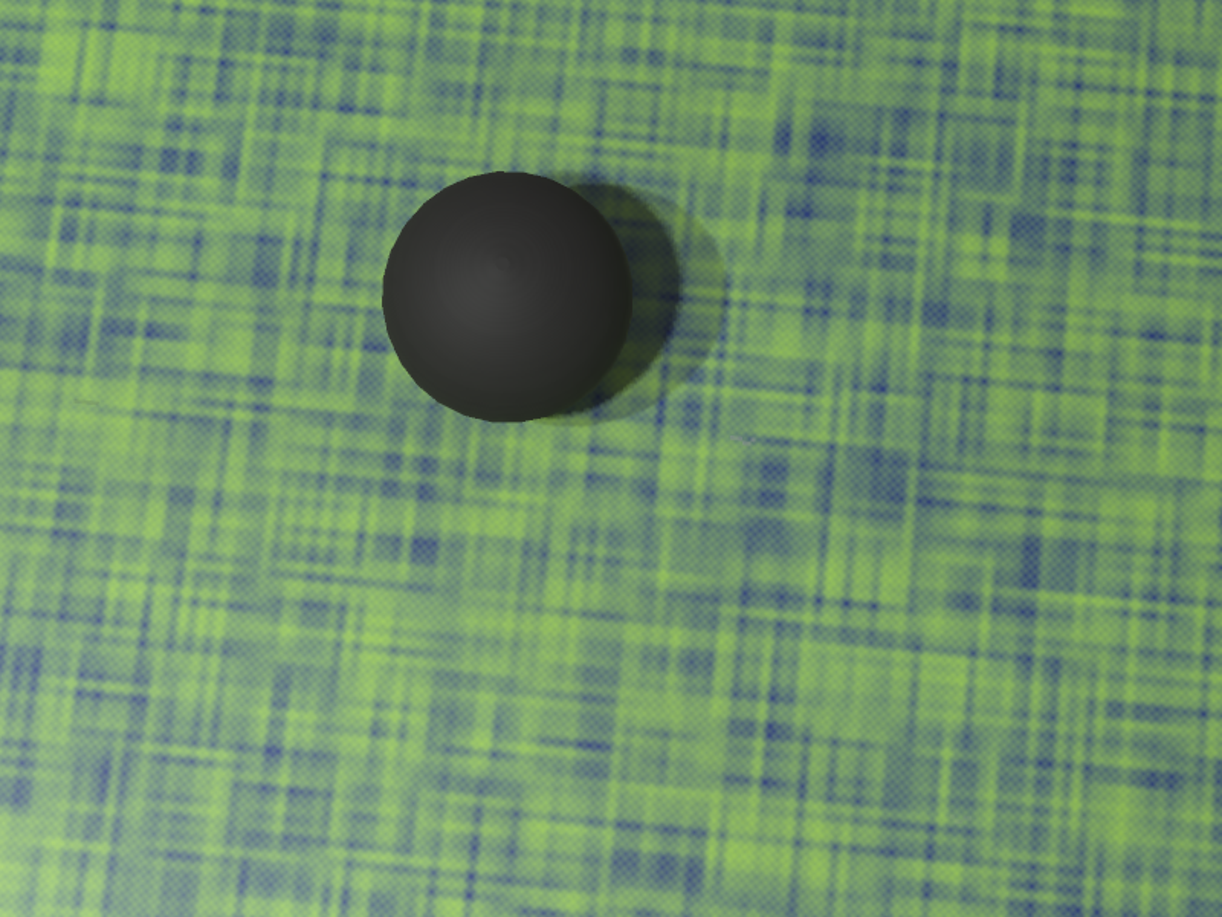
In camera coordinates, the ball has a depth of 36.6 cm.
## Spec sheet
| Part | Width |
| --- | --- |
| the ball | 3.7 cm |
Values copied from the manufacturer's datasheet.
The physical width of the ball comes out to 3.7 cm.
